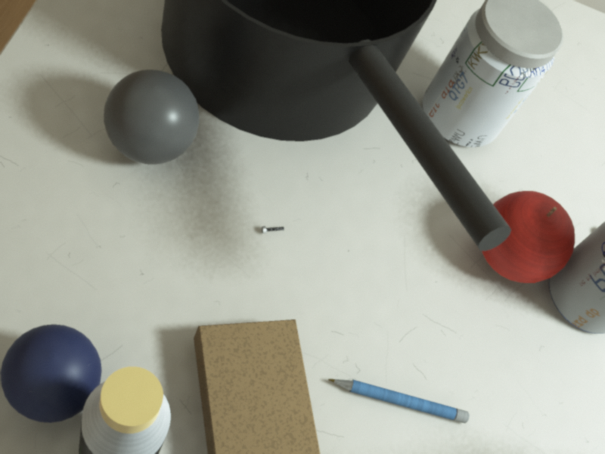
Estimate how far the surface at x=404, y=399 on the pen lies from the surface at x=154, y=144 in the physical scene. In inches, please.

9.5

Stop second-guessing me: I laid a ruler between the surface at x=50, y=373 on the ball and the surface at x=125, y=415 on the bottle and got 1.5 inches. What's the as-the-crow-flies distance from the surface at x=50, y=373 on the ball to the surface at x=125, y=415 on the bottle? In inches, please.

1.5

